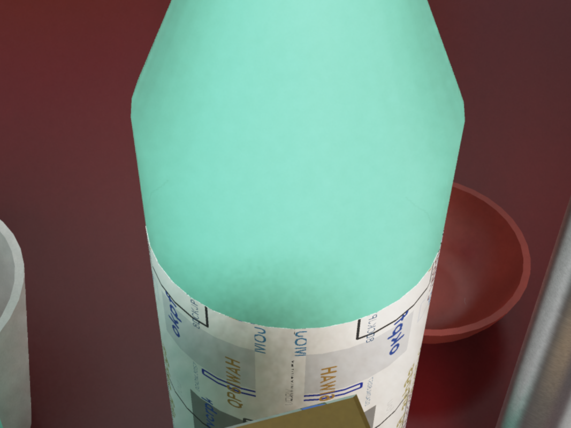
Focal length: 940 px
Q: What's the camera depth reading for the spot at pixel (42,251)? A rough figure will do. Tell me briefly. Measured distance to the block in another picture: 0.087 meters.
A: 0.43 meters from the camera.
